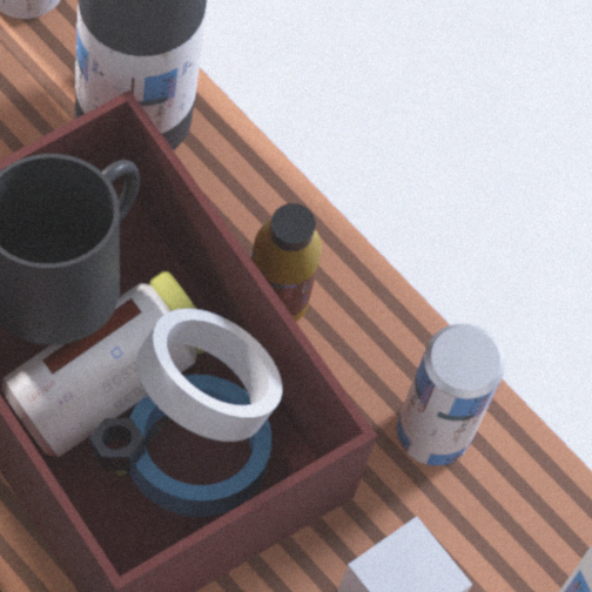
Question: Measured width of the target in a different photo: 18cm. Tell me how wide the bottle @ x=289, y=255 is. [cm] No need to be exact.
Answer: about 5cm

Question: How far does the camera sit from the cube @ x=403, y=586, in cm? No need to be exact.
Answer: about 153cm

